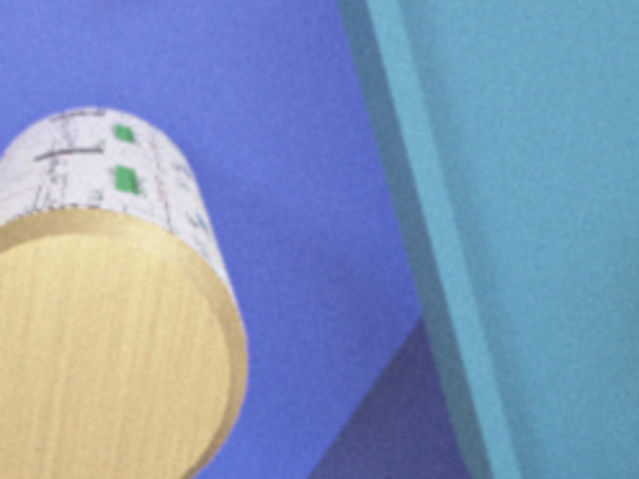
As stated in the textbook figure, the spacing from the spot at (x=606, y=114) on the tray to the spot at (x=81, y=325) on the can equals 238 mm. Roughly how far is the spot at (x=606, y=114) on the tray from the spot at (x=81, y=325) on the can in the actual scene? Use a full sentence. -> Measured in 3D, the distance from the spot at (x=606, y=114) on the tray to the spot at (x=81, y=325) on the can is 238 mm.
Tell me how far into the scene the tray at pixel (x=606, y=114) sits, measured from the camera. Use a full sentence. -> Measured from the camera, the tray at pixel (x=606, y=114) is 375 mm away.
